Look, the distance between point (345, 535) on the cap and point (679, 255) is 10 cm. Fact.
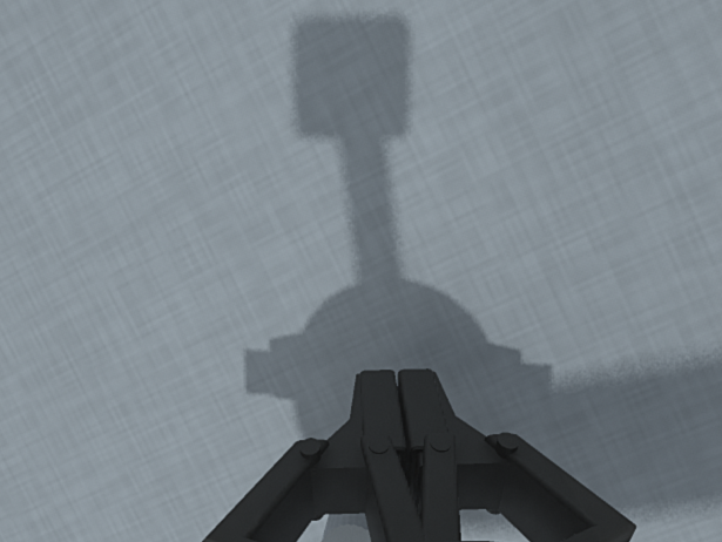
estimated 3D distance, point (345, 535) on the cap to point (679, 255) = 10 cm.
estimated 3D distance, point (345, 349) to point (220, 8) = 9 cm.
